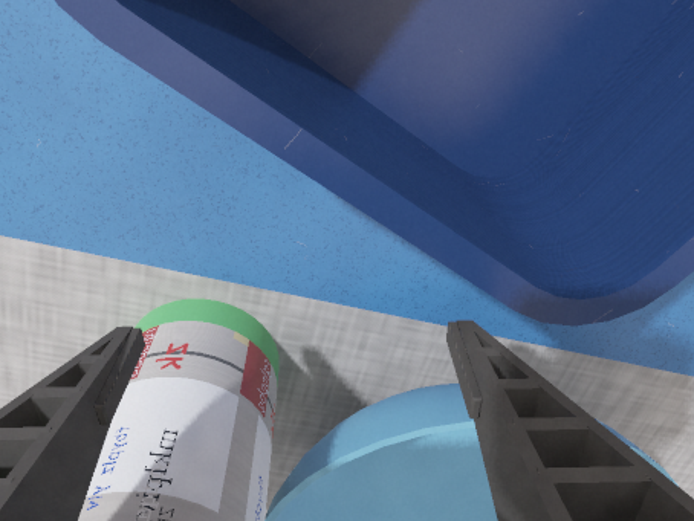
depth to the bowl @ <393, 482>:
0.267 m.
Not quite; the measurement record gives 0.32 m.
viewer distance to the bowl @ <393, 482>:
0.32 m.
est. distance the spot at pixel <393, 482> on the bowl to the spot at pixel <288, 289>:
0.144 m.
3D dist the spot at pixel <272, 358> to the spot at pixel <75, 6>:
0.184 m.
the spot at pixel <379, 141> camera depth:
0.165 m.
